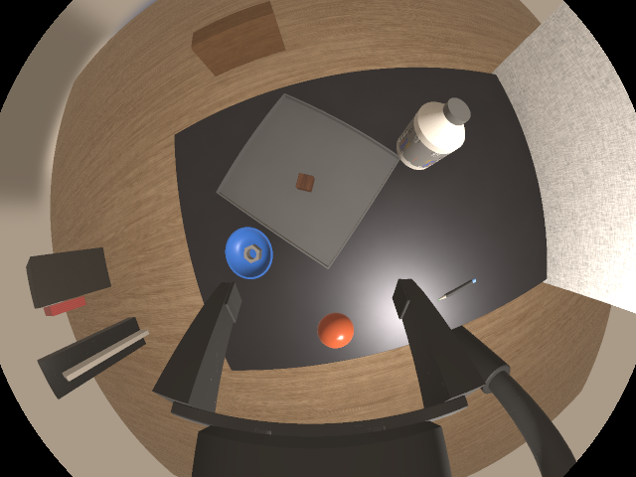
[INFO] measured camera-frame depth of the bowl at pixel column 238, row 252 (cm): 33.5
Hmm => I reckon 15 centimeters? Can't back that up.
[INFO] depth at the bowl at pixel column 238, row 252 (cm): 33.5
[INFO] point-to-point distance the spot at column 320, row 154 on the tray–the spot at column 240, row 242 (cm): 19.2
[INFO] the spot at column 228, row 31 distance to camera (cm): 74.9
